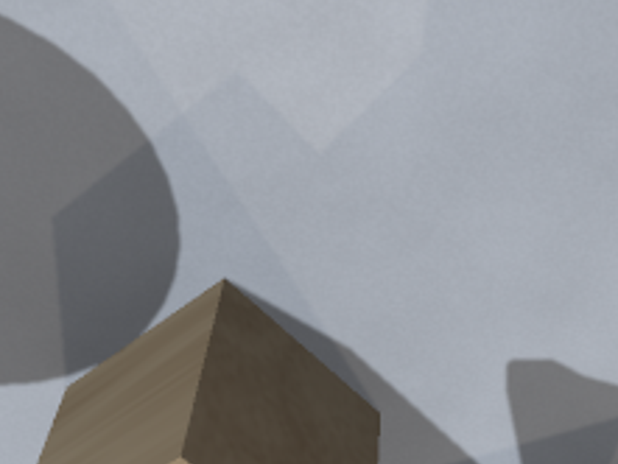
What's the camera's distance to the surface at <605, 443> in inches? That's 7.7 in.
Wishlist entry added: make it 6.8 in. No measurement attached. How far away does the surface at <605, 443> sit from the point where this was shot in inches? Somewhere near 7.7 in.
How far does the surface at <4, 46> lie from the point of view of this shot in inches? Its depth is about 6.3 in.
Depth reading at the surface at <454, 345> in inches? Looks like 7.3 in.
